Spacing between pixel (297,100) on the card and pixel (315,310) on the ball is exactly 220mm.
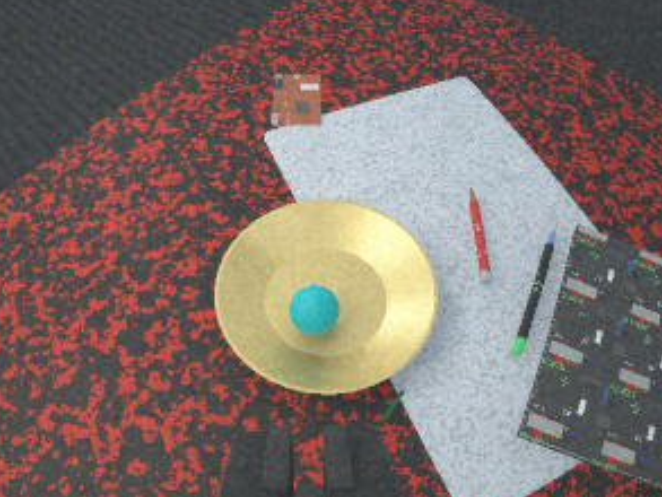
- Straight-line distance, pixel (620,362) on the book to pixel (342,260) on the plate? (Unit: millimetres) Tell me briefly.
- I get 200mm.
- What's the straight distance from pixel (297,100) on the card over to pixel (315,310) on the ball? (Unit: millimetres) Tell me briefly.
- 220mm, going by the figure you gave.
